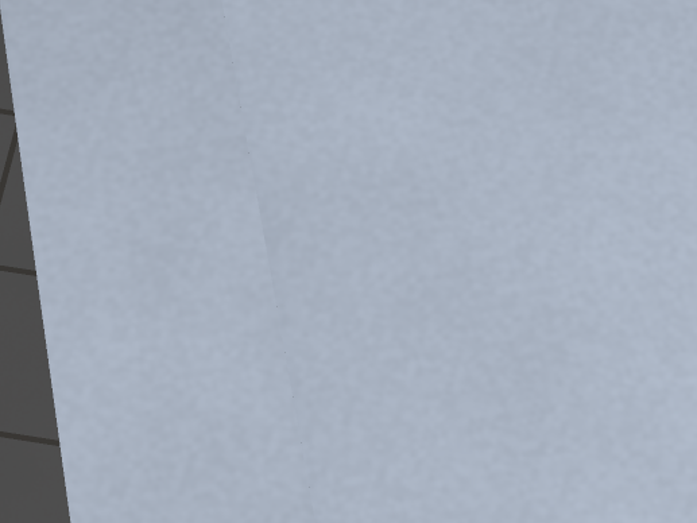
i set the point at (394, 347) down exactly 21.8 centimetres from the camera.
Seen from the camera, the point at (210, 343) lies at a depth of 21.8 centimetres.
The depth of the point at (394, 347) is 21.8 centimetres.
